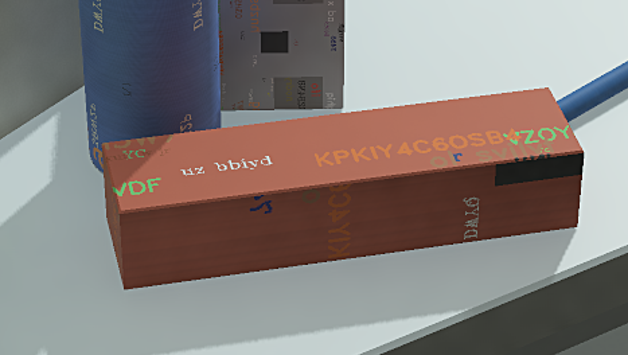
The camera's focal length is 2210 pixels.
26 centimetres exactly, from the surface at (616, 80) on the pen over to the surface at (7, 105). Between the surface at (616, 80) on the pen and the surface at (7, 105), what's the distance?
26 centimetres
